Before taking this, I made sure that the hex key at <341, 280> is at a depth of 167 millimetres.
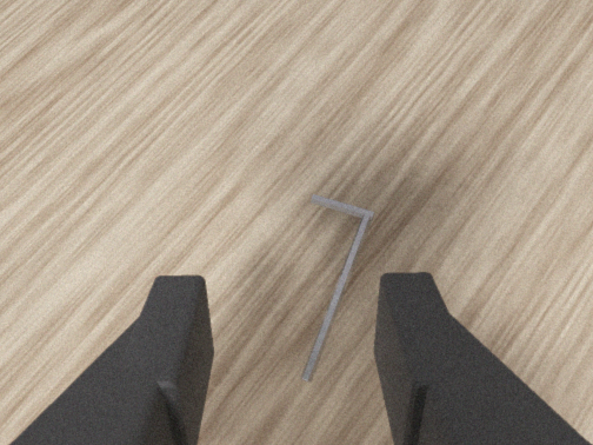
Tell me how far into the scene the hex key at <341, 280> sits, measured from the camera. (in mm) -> The depth is 167 millimetres.
